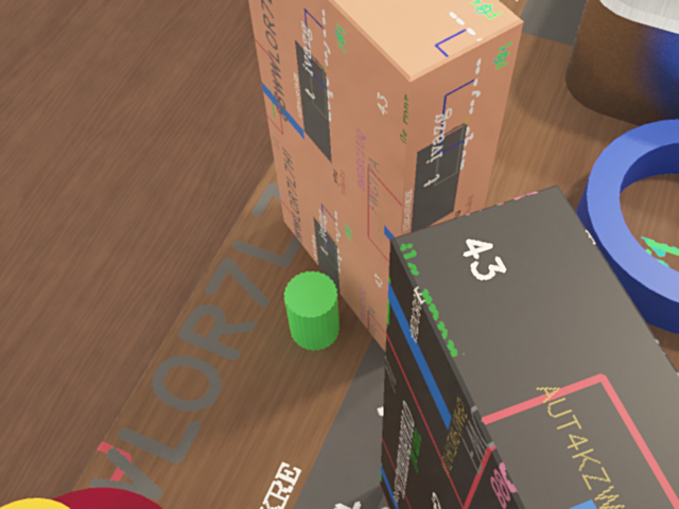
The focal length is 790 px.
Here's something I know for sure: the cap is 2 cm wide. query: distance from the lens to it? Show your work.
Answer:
Real span ~ 2.0 cm (given)
Edge pixels: (288, 312), (337, 309)
Apparent span = sqrt((337 - 288)**2 + (312 - 309)**2) = 49 px
Distance = focal length * real span / apparent span = 790 * 2.0 / 49 = 32.2 cm
